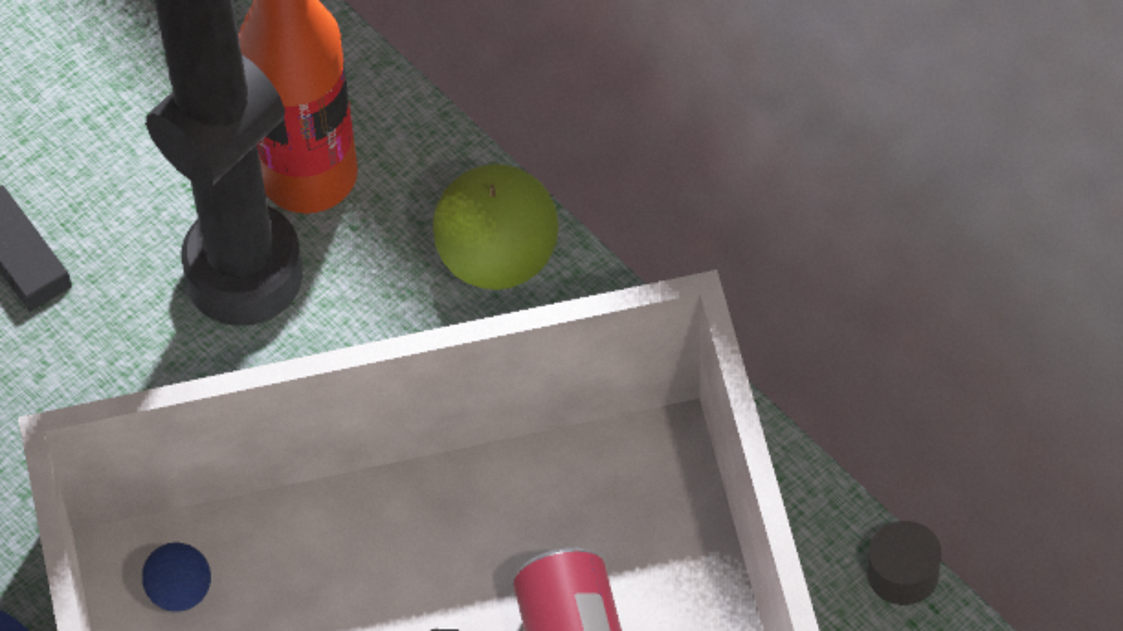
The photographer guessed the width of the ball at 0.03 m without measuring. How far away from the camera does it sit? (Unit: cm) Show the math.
True span ≈ 3.9 cm
Endpoints: (142, 577), (210, 577)
Apparent span = 210 − 142 = 68 px
Focal length ≈ 4110 px
Depth = focal length × true span ÷ apparent span = 4110 × 3.9 ÷ 68 = 235.7 cm
